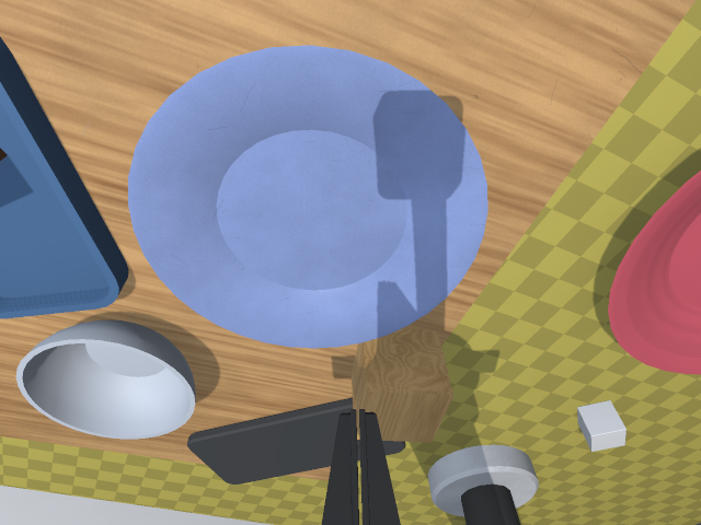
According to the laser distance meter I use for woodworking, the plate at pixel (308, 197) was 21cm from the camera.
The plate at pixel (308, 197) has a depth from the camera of 21cm.
